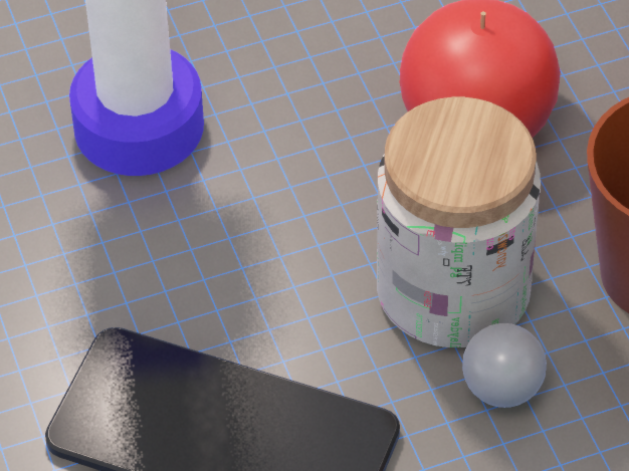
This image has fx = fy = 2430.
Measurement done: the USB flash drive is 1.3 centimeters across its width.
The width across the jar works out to 7 centimeters.
